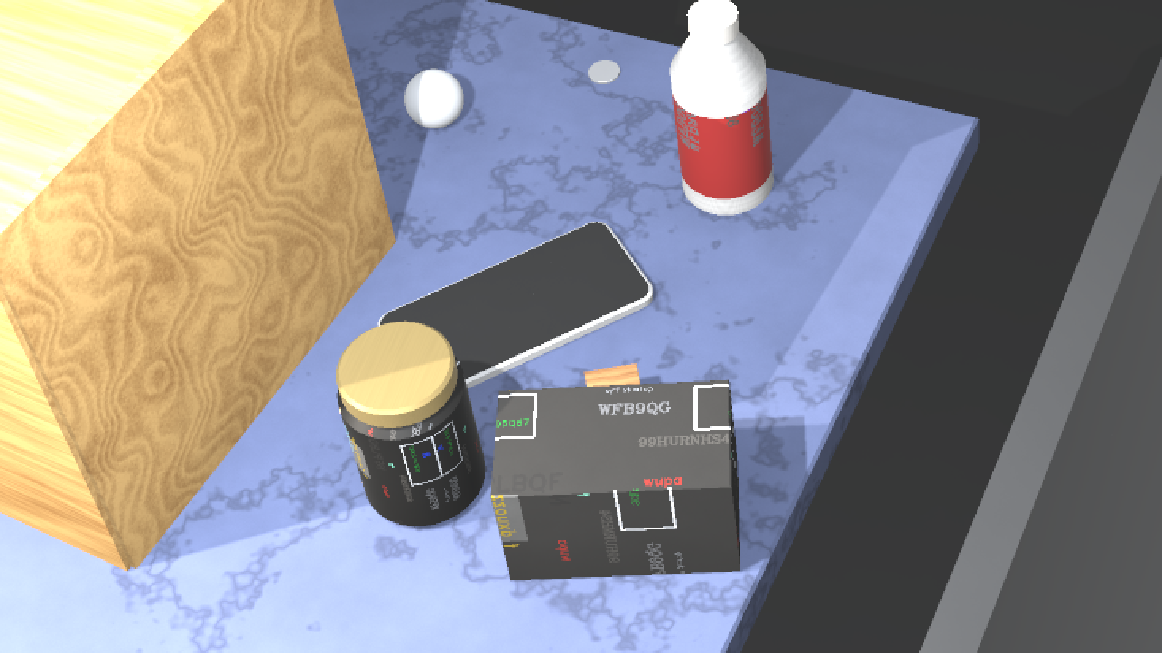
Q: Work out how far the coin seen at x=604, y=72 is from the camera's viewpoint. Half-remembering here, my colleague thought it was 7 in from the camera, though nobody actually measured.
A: Relative to the camera, the coin seen at x=604, y=72 sits at a depth of 57.1 in.
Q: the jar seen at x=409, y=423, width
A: The jar seen at x=409, y=423 has a width of 2.6 in.
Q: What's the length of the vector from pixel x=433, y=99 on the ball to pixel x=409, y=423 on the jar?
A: The distance from pixel x=433, y=99 on the ball to pixel x=409, y=423 on the jar is 12.7 in.
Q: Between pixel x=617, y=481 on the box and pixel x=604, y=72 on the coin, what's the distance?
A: The 3D distance between pixel x=617, y=481 on the box and pixel x=604, y=72 on the coin comes to 16 in.
